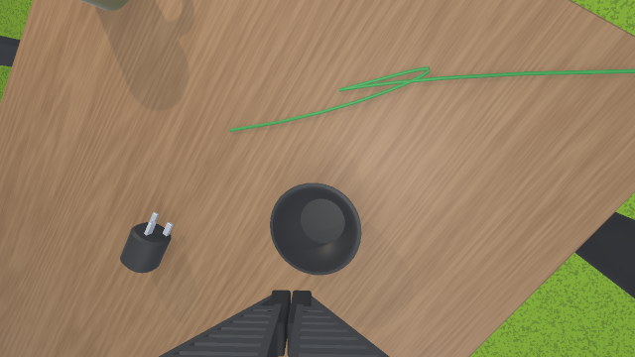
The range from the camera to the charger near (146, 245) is 37.4 cm.
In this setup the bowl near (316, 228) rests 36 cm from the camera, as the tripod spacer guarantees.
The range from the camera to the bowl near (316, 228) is 36 cm.
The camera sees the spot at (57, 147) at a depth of 44.9 cm.
